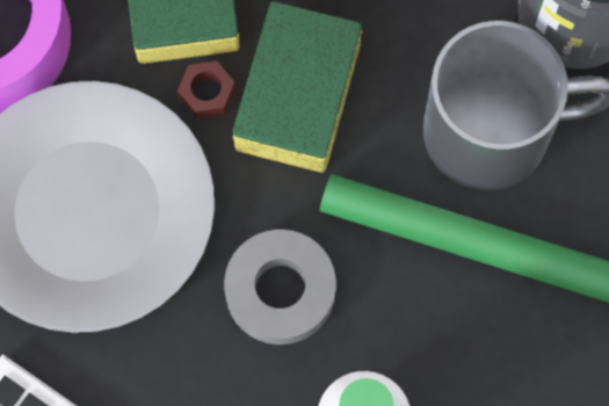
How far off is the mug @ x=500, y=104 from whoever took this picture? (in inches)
45.2

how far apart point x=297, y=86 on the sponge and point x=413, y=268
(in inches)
5.4

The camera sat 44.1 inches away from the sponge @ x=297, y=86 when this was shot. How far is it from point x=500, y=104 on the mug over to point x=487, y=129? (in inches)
0.7

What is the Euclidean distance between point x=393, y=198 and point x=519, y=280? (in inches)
3.8

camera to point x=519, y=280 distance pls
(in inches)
44.2

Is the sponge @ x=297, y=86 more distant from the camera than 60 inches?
no

